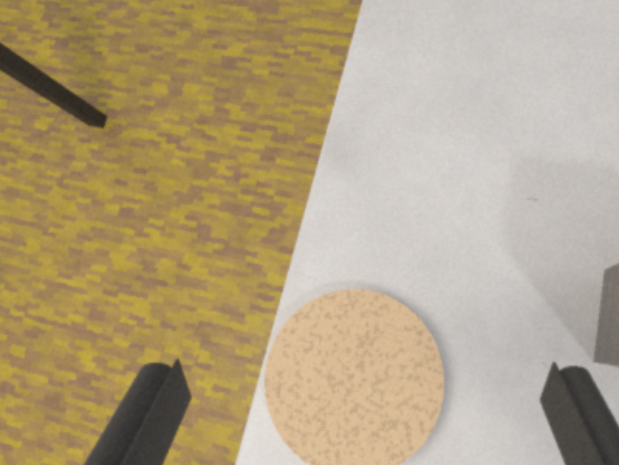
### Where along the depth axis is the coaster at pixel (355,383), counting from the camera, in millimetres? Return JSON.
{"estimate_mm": 205}

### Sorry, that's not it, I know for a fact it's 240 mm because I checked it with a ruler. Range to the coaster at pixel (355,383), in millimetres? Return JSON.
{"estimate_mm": 240}

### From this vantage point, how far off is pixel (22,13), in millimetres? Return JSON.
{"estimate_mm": 1855}

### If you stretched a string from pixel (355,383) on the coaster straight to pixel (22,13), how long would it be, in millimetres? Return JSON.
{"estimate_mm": 2119}

